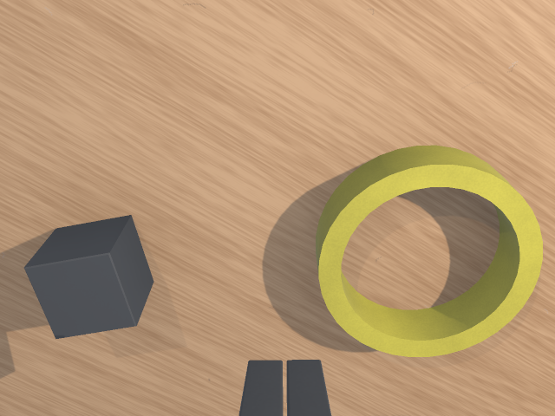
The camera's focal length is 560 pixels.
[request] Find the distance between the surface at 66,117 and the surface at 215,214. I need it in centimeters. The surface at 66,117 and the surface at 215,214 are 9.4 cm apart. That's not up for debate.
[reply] 9.4
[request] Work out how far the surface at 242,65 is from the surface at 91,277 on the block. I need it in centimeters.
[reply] 13.1
